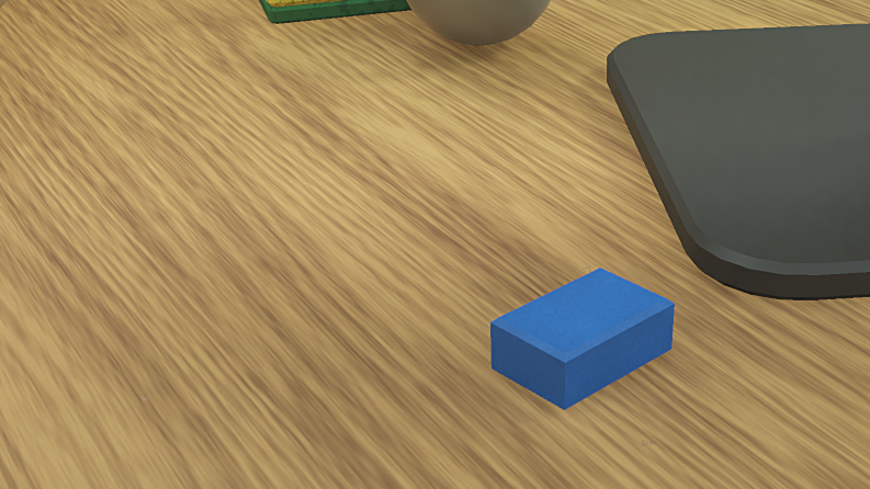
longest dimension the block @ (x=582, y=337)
38 mm
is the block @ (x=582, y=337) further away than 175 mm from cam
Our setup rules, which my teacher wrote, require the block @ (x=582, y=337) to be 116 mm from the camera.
Yes
